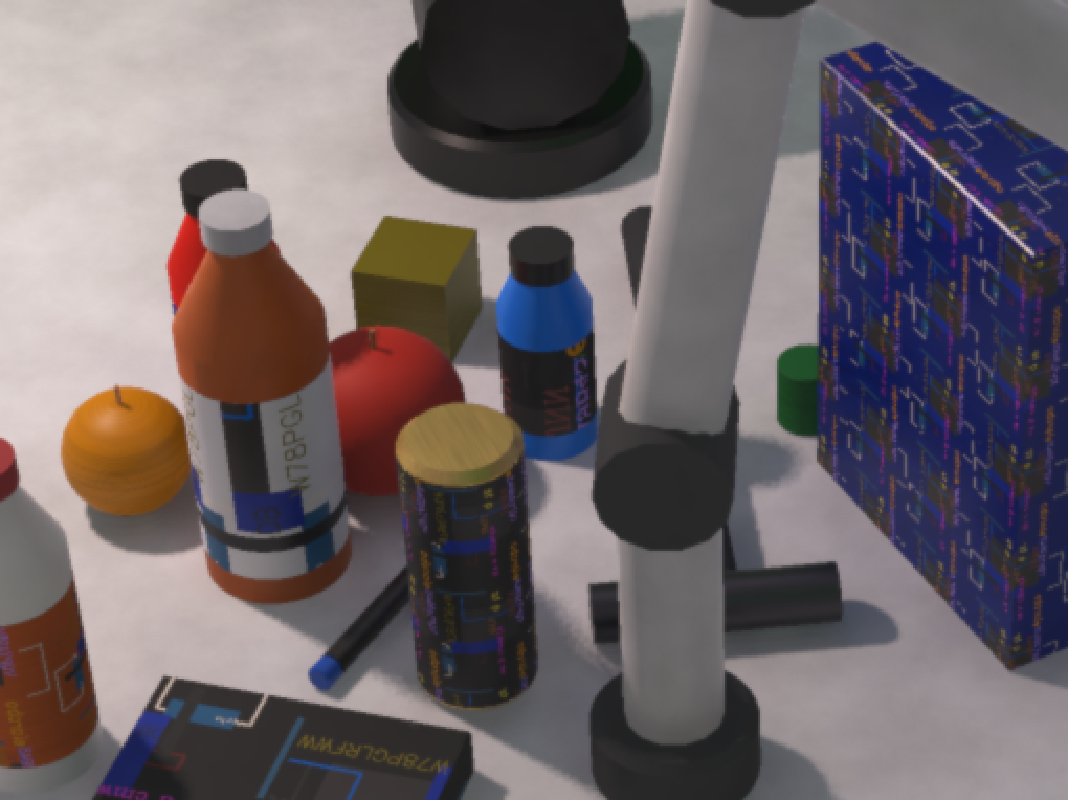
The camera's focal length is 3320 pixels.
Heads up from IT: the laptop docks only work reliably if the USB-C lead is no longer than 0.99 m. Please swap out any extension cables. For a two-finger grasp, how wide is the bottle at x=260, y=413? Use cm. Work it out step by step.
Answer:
Depth ≈ 143.8 cm
Edges: (183, 405), (334, 387)
Size in pixels = √((334 − 183)² + (405 − 387)²) = 152 px
Physical size = depth × size in pixels ÷ focal length = 143.8 × 152 ÷ 3320 = 6.6 cm
